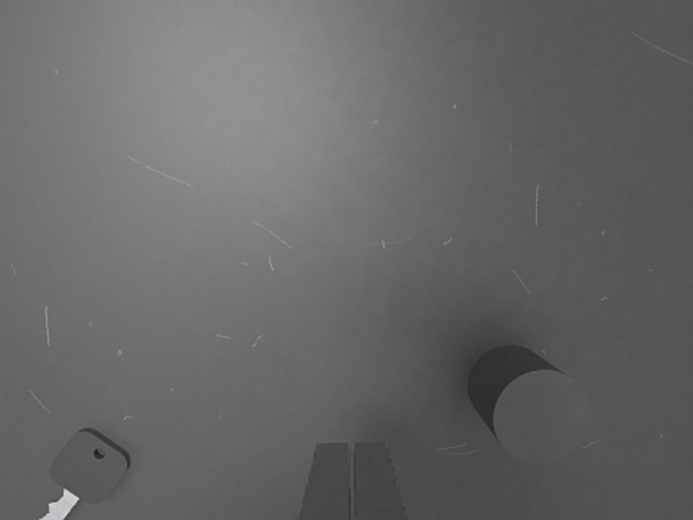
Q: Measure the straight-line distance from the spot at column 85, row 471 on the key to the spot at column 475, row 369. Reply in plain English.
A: I'd say 0.139 m.
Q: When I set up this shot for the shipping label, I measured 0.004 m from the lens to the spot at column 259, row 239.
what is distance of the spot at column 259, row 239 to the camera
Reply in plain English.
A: I think there's been a mix-up: it looks like 0.158 m, not 0.004 m.
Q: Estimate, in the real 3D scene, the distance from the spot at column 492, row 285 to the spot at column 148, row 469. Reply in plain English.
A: Roughly 0.137 m in a straight line.
